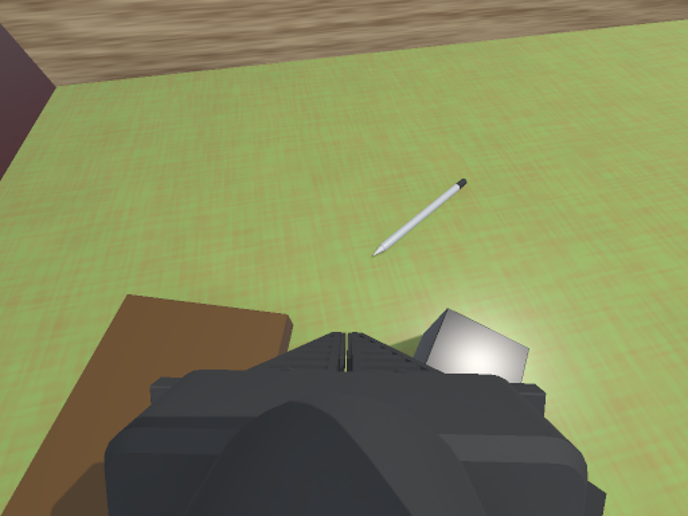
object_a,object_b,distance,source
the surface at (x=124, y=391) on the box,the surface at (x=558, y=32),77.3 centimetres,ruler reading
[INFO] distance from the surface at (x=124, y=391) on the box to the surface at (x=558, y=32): 77.3 centimetres
